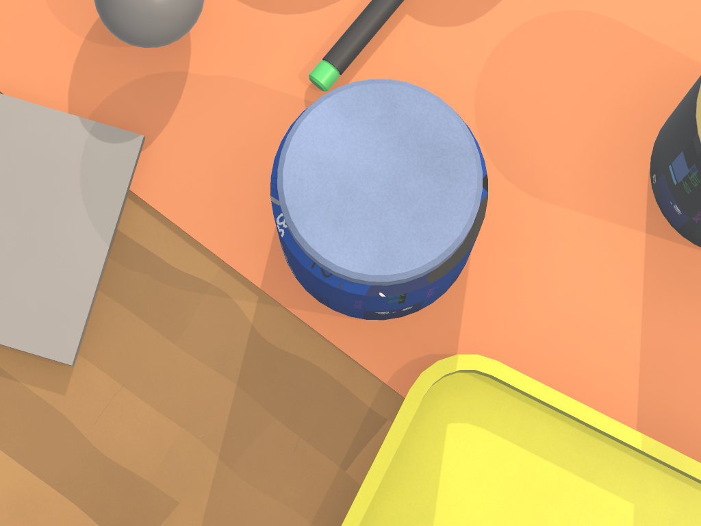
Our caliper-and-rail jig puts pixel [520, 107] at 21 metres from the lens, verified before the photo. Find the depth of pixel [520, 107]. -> That 21 metres doesn't fit this picture. I'd estimate 0.84 metres.
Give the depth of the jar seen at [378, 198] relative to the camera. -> ~0.73 metres
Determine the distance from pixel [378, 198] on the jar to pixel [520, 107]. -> ~0.13 metres
